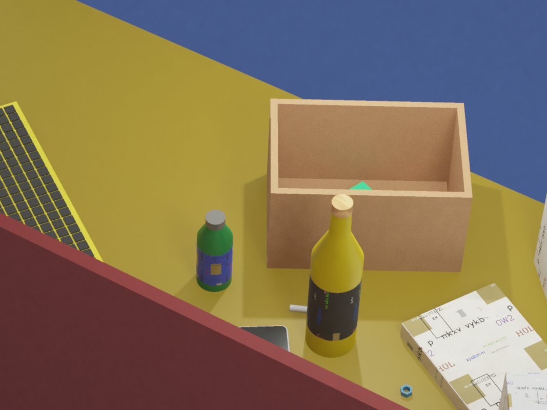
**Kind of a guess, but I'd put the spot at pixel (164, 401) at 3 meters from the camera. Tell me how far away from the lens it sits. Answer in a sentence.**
The depth at the spot at pixel (164, 401) is 2.72 meters.

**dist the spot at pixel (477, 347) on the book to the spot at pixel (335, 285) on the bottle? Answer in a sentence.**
Going straight from the spot at pixel (477, 347) on the book to the spot at pixel (335, 285) on the bottle covers 0.26 meters.

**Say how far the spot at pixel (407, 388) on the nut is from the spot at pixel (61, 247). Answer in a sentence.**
The spot at pixel (407, 388) on the nut and the spot at pixel (61, 247) are 0.67 meters apart.

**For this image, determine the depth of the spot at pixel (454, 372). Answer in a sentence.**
The camera is separated from the spot at pixel (454, 372) by 3.05 meters.

